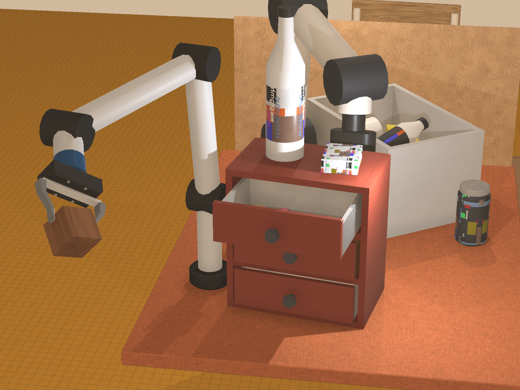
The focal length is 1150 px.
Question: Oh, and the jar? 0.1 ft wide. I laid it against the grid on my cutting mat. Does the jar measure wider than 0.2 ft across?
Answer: No.

